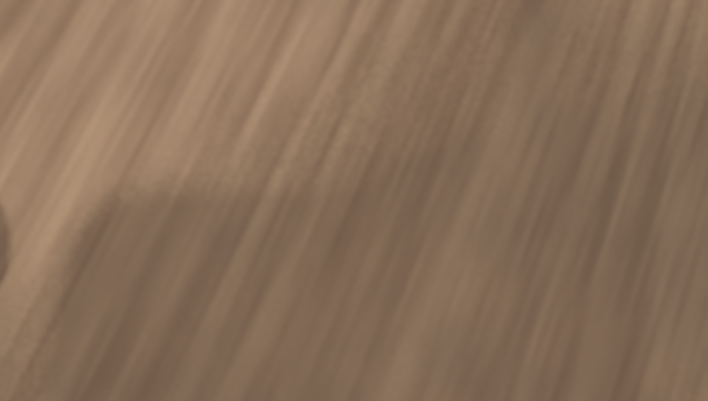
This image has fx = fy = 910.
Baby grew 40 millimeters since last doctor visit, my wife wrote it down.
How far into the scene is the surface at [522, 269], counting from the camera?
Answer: Around 214 millimeters
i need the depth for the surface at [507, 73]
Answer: Around 234 millimeters
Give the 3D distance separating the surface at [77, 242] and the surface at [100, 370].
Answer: Around 30 millimeters
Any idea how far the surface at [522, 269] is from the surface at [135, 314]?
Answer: Around 88 millimeters
